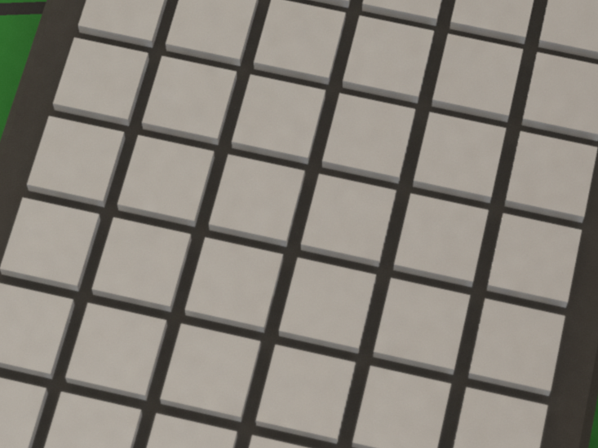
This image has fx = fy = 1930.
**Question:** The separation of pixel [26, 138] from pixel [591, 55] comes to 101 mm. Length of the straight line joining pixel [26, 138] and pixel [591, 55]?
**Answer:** 101 mm

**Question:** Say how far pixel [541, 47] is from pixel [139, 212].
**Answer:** 78 mm

